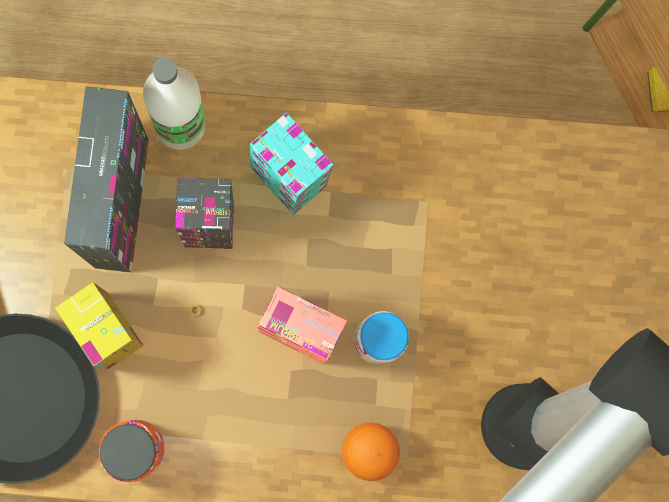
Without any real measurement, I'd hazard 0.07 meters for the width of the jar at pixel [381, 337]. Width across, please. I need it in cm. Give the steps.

Distance from the camera ≈ 162.2 cm
Endpoints: (356, 350), (405, 325)
Span in the image = sqrt((405 - 356)^2 + (350 - 325)^2) = 55 px
Focal length ≈ 1170 px
Physical span = distance from the camera * span in the image / focal length = 162.2 * 55 / 1170 = 7.6 cm
